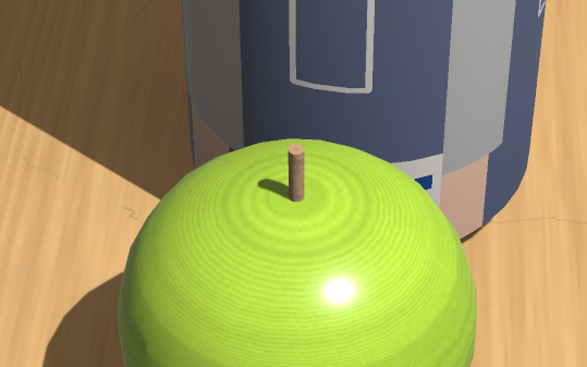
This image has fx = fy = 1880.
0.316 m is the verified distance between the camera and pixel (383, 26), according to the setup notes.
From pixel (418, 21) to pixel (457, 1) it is 0.007 m.
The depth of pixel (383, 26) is 0.316 m.
